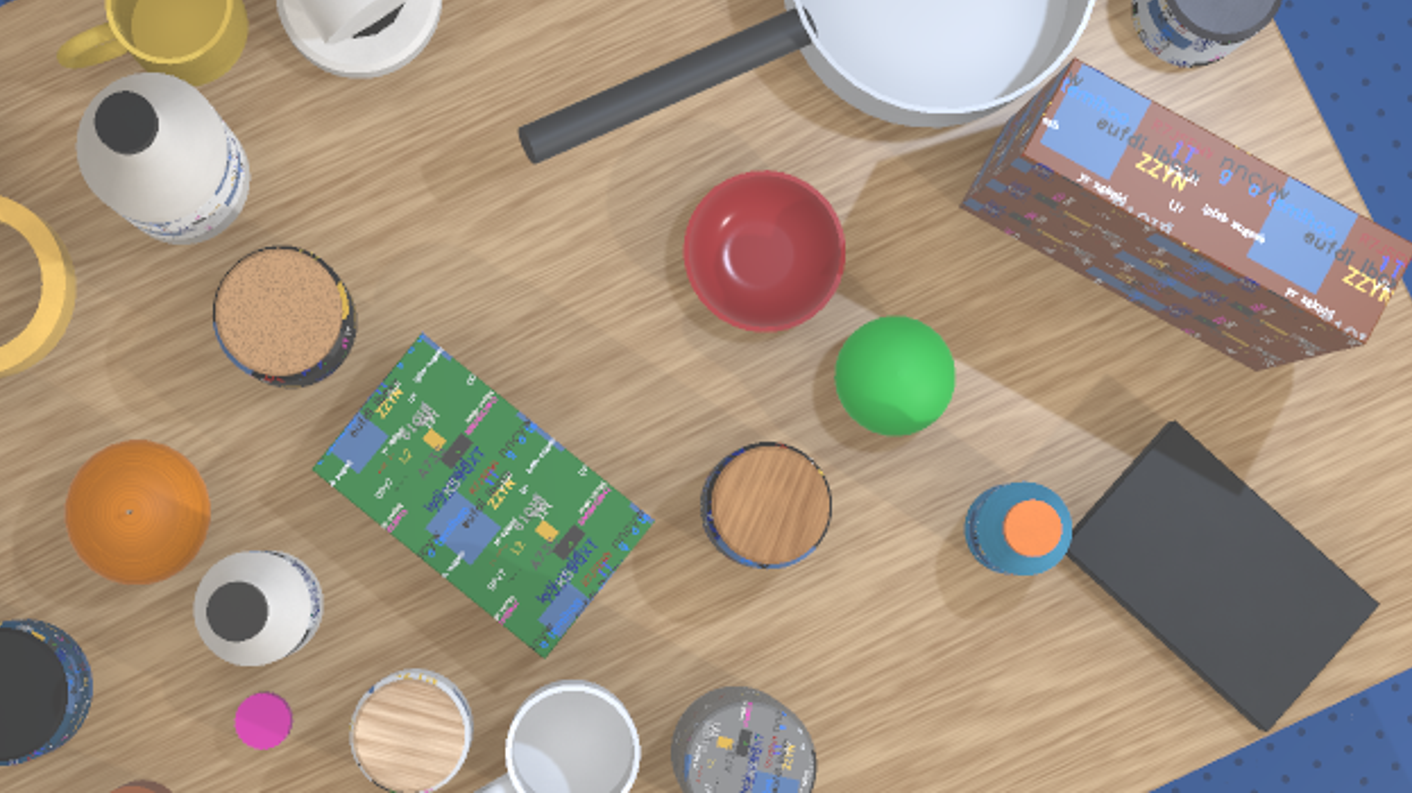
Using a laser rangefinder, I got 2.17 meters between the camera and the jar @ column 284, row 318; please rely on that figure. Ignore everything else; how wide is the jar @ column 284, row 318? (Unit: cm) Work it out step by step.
Depth ≈ 217.0 cm, as given
Opposite edges: (234, 266), (334, 367)
Apparent span = sqrt((334 - 234)^2 + (367 - 266)^2) = 142 px
Focal length ≈ 3930 px
Physical span = depth * apparent span / focal length = 217.0 * 142 / 3930 = 7.8 cm
